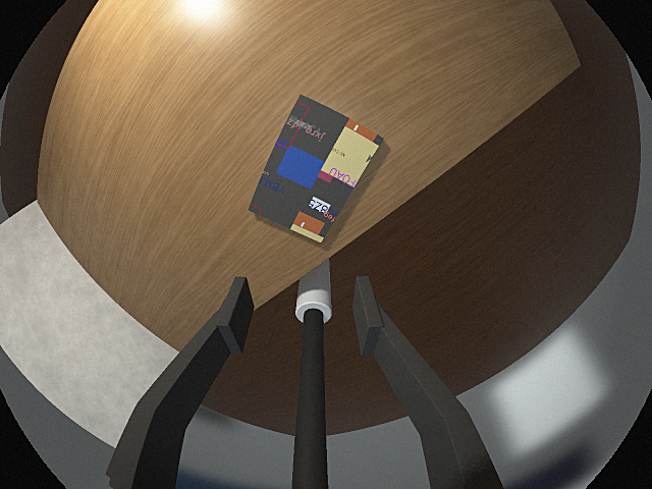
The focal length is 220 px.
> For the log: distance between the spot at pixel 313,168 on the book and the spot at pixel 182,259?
383 millimetres
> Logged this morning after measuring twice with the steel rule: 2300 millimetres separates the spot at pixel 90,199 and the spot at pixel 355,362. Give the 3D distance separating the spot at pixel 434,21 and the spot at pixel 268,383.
3084 millimetres
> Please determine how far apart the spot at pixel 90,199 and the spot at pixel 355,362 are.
2300 millimetres
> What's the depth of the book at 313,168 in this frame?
376 millimetres
